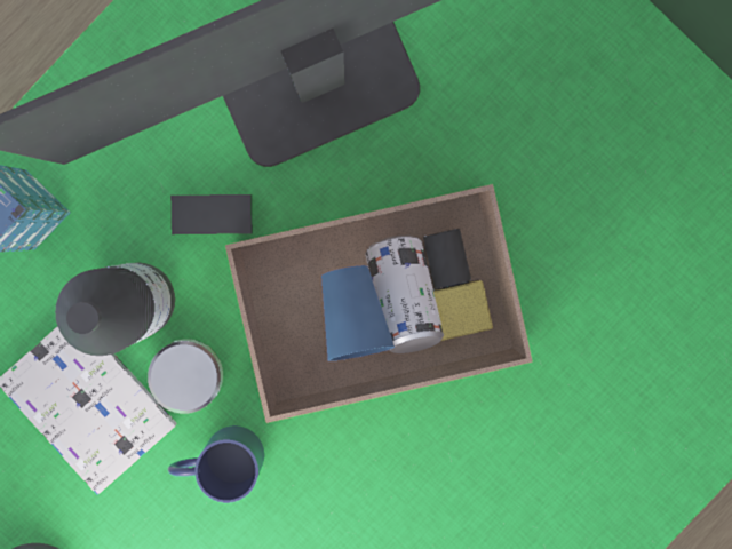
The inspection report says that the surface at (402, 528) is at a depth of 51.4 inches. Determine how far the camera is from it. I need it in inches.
The surface at (402, 528) has a depth from the camera of 51.4 inches.
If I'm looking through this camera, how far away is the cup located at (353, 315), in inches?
Seen from the camera, the cup located at (353, 315) lies at a depth of 46.1 inches.
